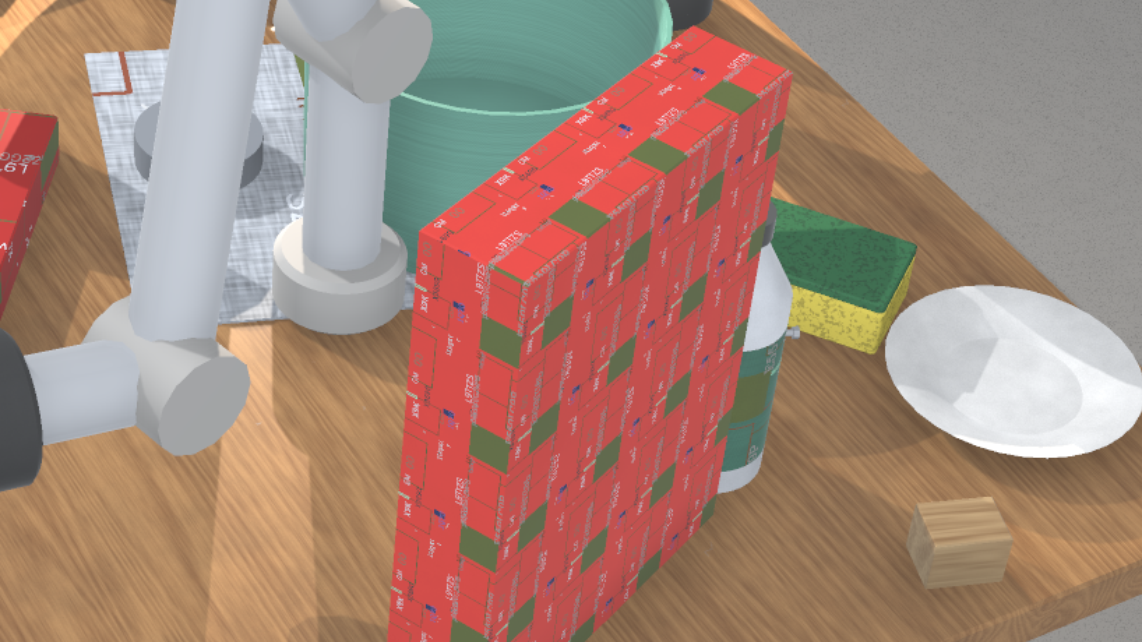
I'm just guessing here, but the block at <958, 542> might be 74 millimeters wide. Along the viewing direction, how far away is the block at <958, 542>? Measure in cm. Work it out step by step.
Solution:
Physical span ≈ 5.2 cm
Opposite edges: (908, 547), (1011, 537)
Span in pixels = sqrt((1011 - 908)^2 + (547 - 537)^2) = 103 px
Focal length ≈ 2730 px
Depth = focal length * physical span / span in pixels = 2730 * 5.2 / 103 = 137.8 cm
